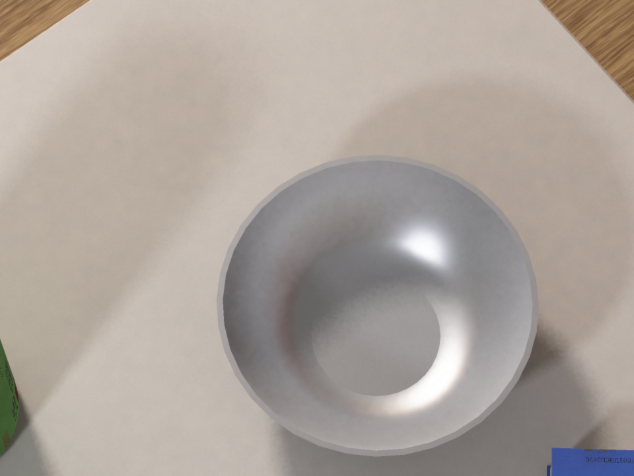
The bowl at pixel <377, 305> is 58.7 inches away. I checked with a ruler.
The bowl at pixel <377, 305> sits 58.7 inches from the camera.
